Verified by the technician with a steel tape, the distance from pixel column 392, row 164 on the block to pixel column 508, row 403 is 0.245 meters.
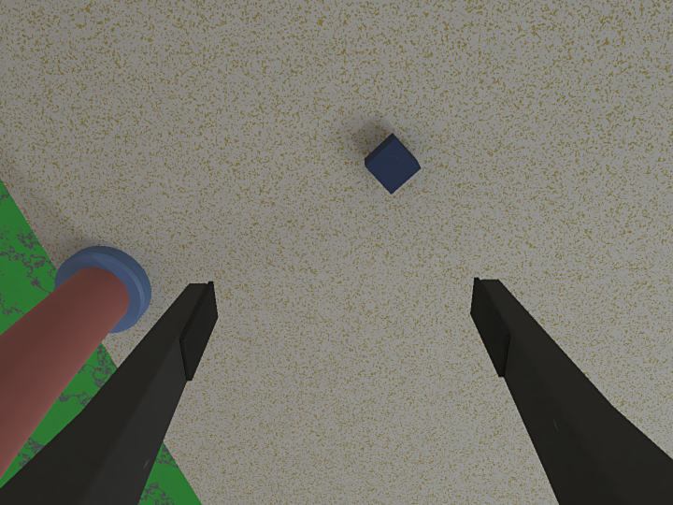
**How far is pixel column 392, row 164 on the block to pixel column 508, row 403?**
0.245 meters.

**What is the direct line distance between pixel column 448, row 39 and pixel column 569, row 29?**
0.078 meters.

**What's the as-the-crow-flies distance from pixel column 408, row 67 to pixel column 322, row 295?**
0.183 meters.

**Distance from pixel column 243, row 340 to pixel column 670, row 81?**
0.368 meters.

